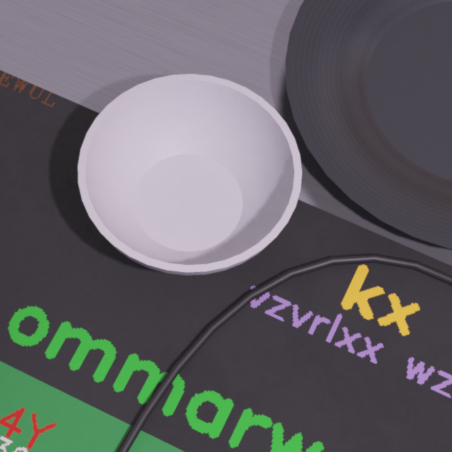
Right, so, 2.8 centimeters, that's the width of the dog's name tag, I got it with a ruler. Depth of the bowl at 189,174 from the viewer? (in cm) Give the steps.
True size ≈ 8.8 cm
Edge pixels: (115, 98), (264, 247)
Apparent size = √((264 − 115)² + (247 − 98)²) = 211 px
Focal length ≈ 1170 px
Distance = focal length × true size ÷ apparent size = 1170 × 8.8 ÷ 211 = 48.8 cm
